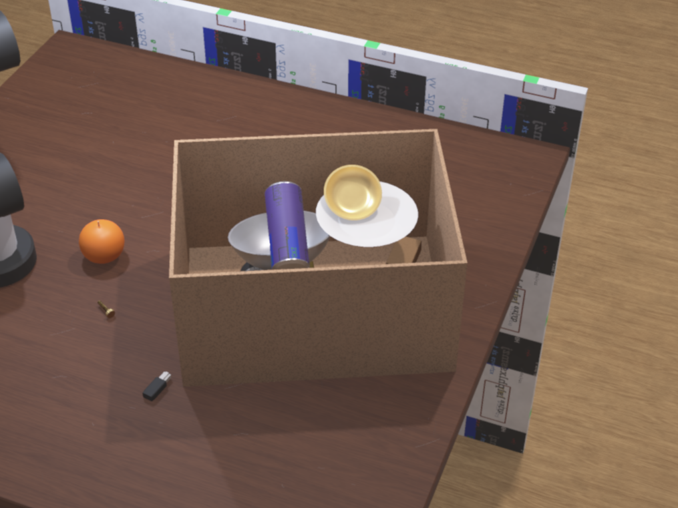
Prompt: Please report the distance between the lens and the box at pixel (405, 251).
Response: About 1.85 m

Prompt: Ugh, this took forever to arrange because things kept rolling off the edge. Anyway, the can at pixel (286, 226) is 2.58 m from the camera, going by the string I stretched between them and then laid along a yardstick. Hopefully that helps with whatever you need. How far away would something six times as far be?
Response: 15.48 m

